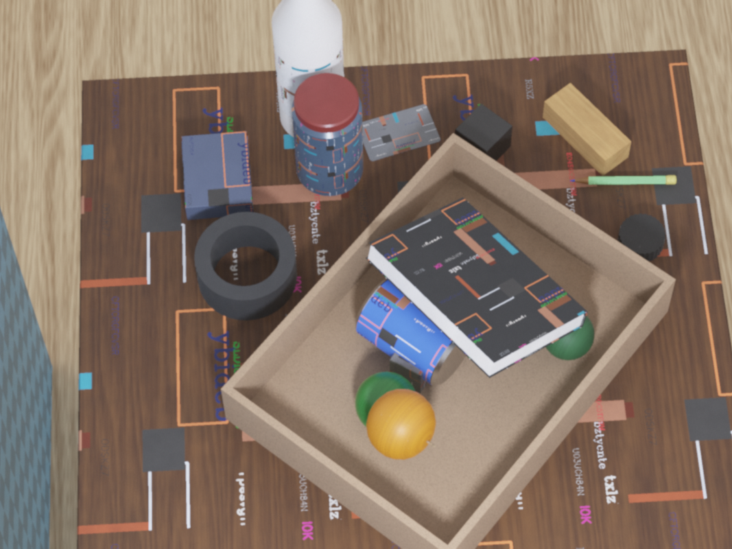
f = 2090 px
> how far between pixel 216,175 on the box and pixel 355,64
1.07 m
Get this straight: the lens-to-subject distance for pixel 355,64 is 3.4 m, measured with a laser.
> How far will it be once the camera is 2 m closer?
1.4 m
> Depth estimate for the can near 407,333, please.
2.22 m
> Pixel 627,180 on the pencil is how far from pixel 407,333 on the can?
0.34 m
